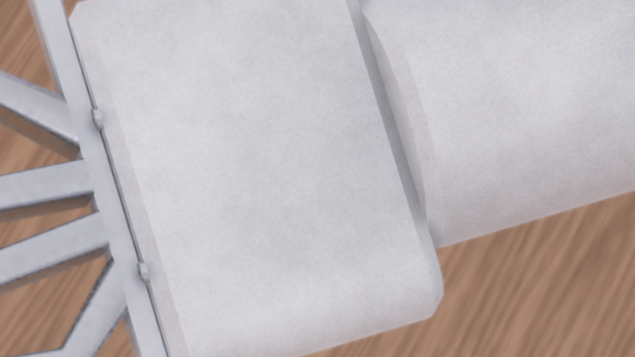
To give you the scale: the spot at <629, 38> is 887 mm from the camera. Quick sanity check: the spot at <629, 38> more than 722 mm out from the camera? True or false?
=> true
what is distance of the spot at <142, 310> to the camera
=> around 889 mm
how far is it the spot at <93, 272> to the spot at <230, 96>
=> around 1246 mm
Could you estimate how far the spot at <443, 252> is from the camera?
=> around 2126 mm
